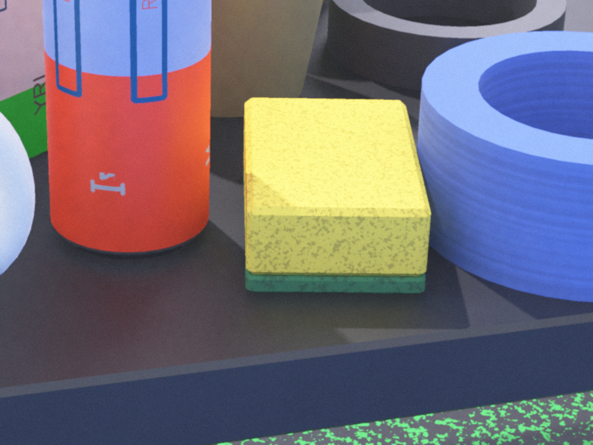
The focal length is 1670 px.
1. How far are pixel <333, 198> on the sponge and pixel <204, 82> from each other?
5.6 cm
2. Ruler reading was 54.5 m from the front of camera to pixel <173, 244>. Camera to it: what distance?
About 54.5 cm, going by the photo. Is 54.5 m a typo?
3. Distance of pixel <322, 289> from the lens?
52.9 cm
